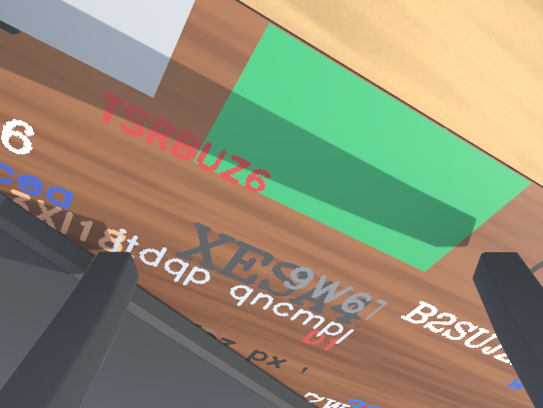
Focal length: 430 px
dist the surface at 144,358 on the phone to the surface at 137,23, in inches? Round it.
4 inches.
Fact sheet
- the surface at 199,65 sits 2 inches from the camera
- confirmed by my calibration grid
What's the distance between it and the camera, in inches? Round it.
2 inches.
